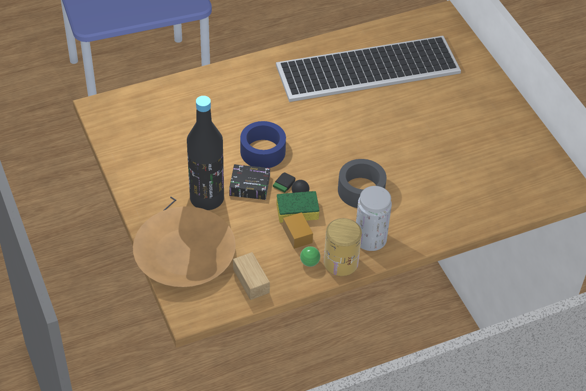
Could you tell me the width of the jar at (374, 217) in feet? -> 0.2 ft
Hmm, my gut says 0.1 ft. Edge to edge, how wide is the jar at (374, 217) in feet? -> 0.2 ft
